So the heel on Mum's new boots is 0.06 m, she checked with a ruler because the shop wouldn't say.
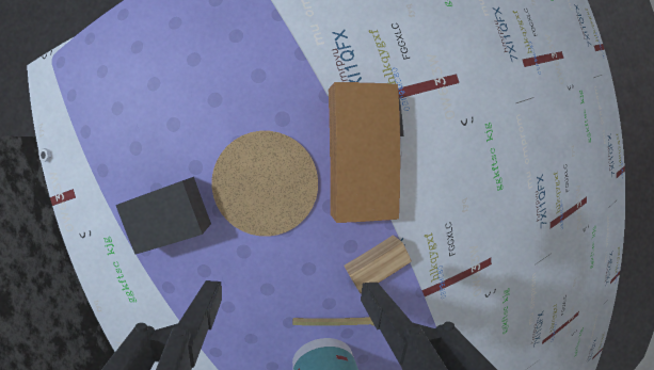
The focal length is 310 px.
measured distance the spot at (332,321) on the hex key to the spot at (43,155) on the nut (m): 0.347
